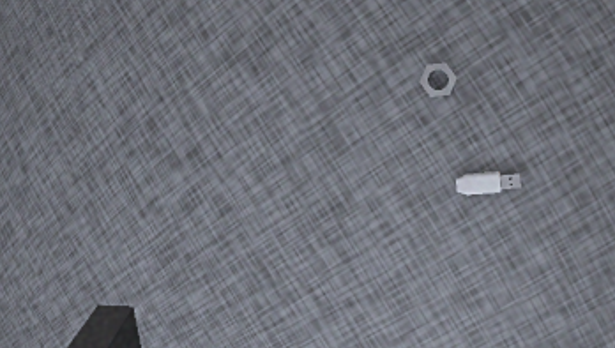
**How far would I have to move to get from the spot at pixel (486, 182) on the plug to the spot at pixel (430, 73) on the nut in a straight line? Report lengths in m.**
Roughly 0.072 metres

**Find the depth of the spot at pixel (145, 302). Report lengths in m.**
Roughly 0.418 metres

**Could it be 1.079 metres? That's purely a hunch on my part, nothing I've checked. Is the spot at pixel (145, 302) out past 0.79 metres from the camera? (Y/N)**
N

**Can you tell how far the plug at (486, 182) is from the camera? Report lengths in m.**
Roughly 0.312 metres

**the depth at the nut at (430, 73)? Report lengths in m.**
Roughly 0.322 metres

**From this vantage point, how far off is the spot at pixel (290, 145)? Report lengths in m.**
Roughly 0.366 metres

